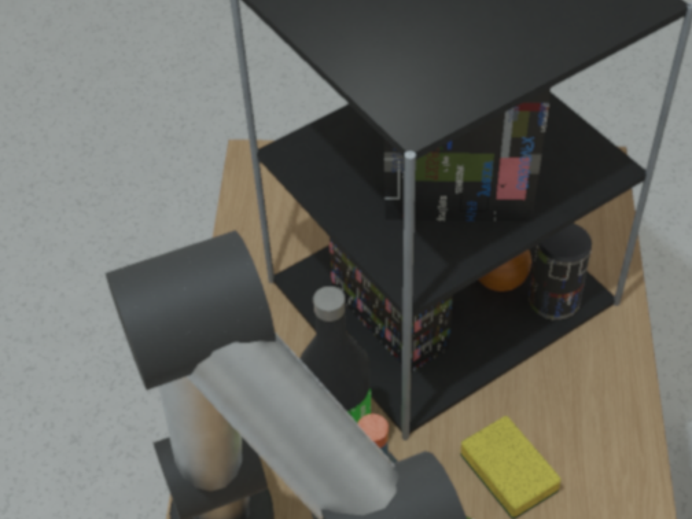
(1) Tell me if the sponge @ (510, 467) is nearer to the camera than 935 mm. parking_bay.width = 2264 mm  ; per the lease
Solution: No.
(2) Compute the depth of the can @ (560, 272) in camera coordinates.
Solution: Along the camera's viewing axis, the can @ (560, 272) is 1386 mm out.
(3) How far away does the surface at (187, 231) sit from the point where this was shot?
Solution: Relative to the camera, the surface at (187, 231) sits at a depth of 2656 mm.
